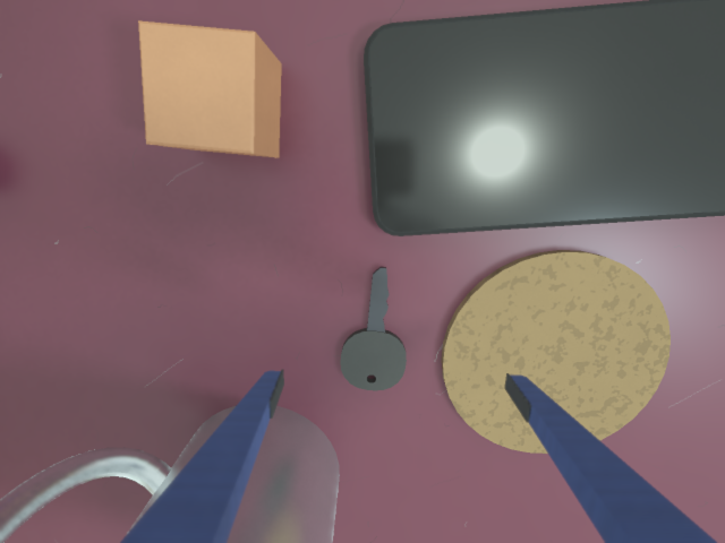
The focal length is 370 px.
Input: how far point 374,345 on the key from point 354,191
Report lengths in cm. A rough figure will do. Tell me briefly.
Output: Point 374,345 on the key and point 354,191 are 6 centimetres apart.
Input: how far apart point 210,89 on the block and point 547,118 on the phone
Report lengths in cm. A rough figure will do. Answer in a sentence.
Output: A straight line from point 210,89 on the block to point 547,118 on the phone would be 11 centimetres long.
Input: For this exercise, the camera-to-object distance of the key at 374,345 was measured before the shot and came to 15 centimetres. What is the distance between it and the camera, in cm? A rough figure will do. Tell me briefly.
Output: The key at 374,345 is at a depth of 15 centimetres.
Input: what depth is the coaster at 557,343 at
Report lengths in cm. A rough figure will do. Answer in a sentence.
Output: The camera sees the coaster at 557,343 at a depth of 15 centimetres.
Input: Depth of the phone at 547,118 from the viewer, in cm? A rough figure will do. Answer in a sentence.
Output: The camera is separated from the phone at 547,118 by 12 centimetres.
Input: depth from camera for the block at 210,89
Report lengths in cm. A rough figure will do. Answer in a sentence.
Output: Measured from the camera, the block at 210,89 is 10 centimetres away.
